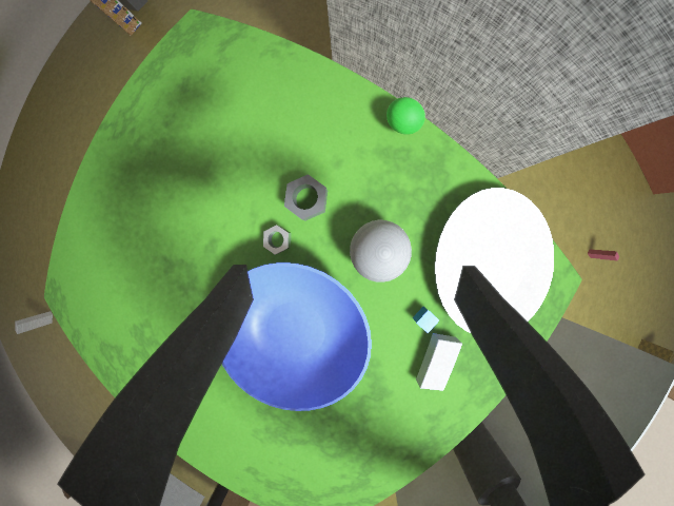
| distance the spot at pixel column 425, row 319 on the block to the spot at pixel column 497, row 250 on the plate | 4.5 in |
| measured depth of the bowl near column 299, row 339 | 10.7 in |
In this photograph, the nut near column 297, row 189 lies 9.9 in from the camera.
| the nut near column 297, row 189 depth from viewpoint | 9.9 in |
